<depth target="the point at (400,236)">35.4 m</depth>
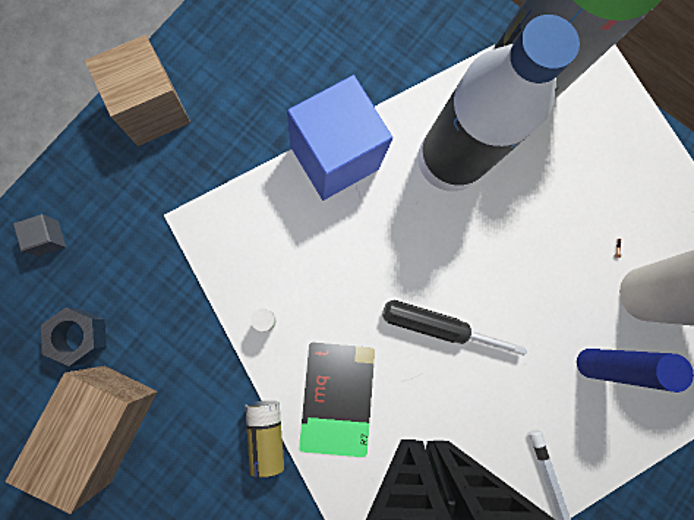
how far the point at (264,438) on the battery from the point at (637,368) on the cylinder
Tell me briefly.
About 26.2cm, straight-line.
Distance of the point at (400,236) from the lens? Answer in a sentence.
Roughly 35.4cm. The 35.4 m figure must have the wrong number or unit.
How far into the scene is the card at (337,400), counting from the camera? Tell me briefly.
32.4cm.
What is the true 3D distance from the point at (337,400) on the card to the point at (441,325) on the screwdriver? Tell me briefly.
Around 10.1cm.
